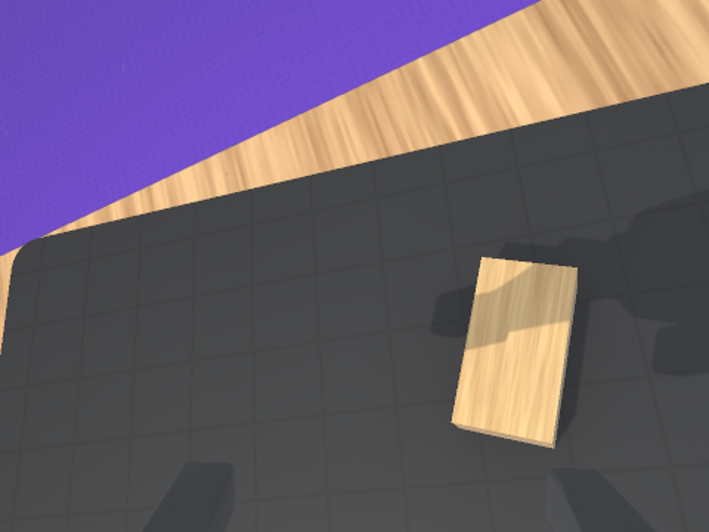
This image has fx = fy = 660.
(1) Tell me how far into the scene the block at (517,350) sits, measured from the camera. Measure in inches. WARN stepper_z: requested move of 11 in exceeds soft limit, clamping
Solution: 8.1 in
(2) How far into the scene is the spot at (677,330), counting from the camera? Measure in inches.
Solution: 8.3 in
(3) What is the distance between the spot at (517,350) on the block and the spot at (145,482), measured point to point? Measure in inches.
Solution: 5.8 in
